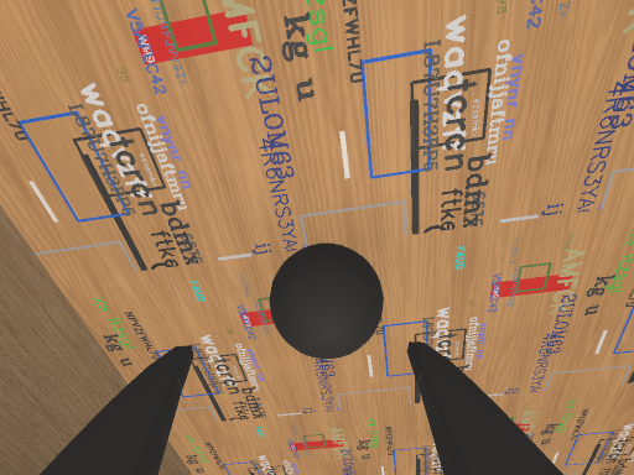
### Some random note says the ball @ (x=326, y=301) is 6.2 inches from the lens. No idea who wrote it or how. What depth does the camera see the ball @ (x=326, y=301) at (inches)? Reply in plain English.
The z-distance from the camera to the ball @ (x=326, y=301) is 6.3 inches.

